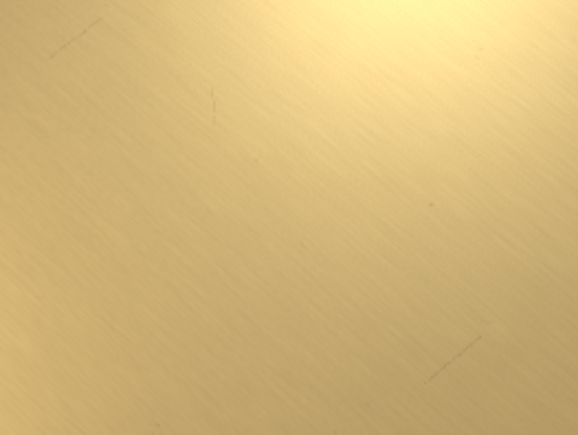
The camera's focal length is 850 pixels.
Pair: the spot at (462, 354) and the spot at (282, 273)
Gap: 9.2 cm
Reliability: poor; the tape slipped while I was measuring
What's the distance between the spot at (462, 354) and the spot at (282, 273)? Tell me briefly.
About 7.9 cm.
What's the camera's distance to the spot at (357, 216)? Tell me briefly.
Roughly 36.8 cm.
